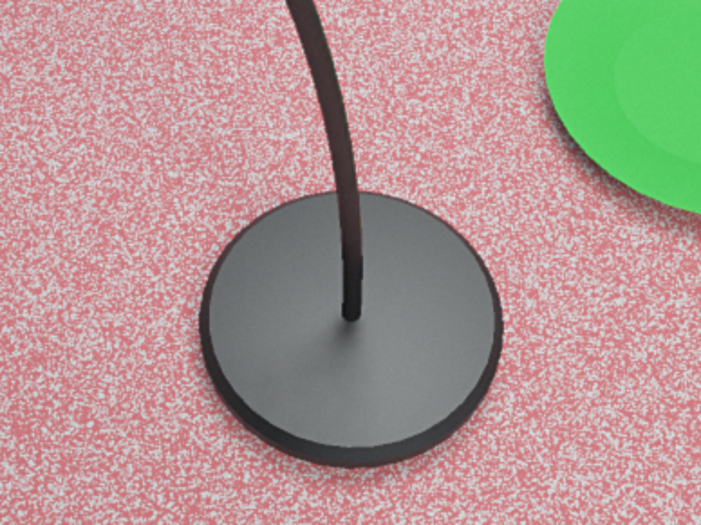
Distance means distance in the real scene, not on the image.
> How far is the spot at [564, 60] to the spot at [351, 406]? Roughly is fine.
Approximately 22 centimetres
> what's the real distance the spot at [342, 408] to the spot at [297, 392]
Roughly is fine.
Approximately 2 centimetres
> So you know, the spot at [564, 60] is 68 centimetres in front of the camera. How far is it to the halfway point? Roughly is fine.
34 centimetres
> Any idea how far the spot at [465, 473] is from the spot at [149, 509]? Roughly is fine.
Approximately 14 centimetres
